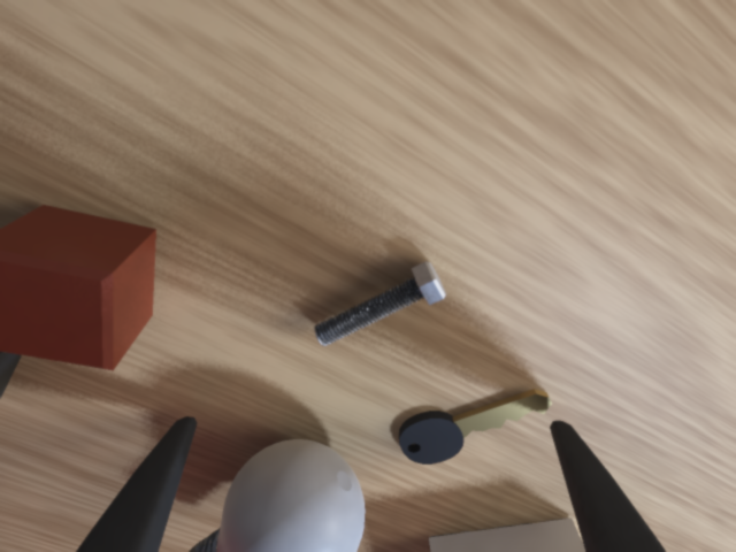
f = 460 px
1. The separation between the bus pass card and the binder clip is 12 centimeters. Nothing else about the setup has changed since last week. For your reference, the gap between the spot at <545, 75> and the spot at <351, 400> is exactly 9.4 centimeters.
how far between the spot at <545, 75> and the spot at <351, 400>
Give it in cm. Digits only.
9.4
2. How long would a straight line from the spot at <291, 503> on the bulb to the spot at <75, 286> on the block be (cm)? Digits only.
6.7
